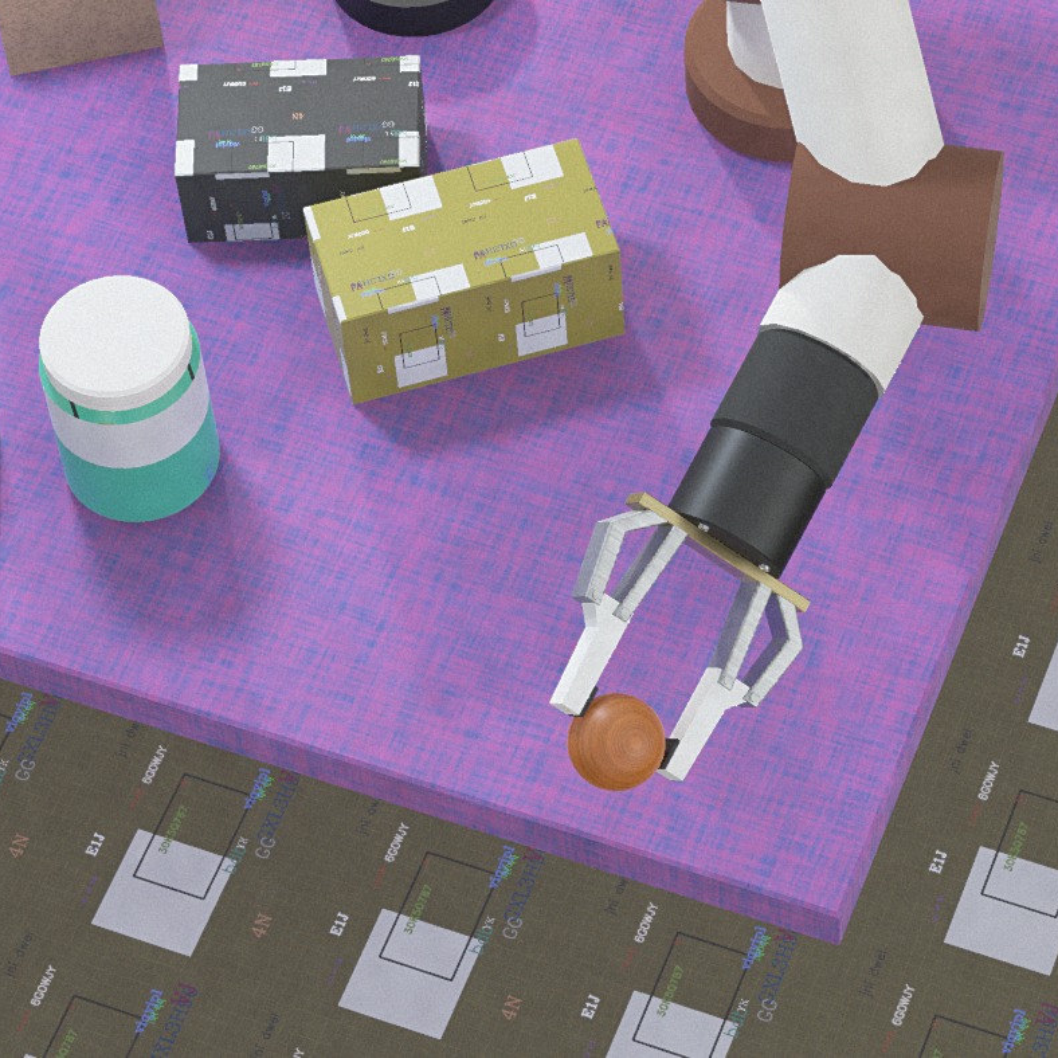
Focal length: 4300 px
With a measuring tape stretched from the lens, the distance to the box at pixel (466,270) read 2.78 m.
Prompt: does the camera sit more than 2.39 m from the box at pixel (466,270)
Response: yes

